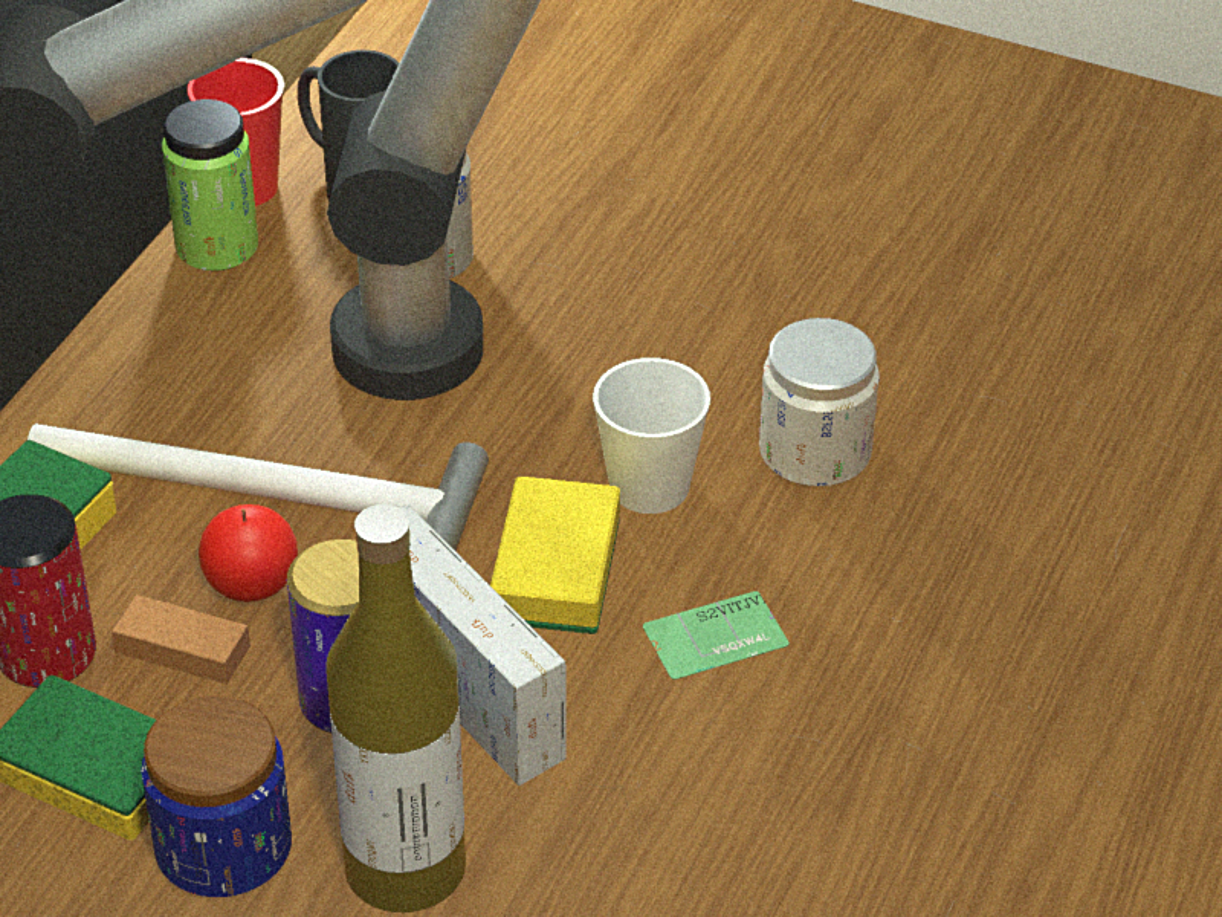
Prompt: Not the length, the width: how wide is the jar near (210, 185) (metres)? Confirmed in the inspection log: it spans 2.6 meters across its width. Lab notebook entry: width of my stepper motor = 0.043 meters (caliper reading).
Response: 2.6 meters can't be right. It looks like about 0.06 meters.

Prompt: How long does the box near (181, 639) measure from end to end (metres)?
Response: 0.09 meters

